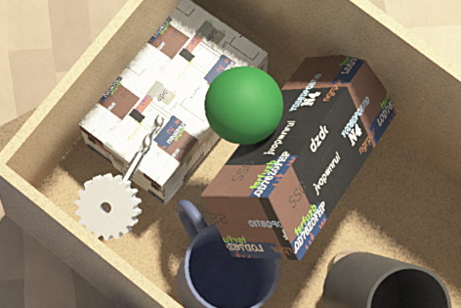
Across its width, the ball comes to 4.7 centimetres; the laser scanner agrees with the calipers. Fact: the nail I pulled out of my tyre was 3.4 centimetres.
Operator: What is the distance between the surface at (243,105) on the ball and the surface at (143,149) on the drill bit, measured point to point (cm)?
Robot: 9.5
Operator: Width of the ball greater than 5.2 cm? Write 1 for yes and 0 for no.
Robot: 0
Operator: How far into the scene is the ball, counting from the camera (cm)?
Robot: 78.3
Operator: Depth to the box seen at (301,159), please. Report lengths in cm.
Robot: 77.9
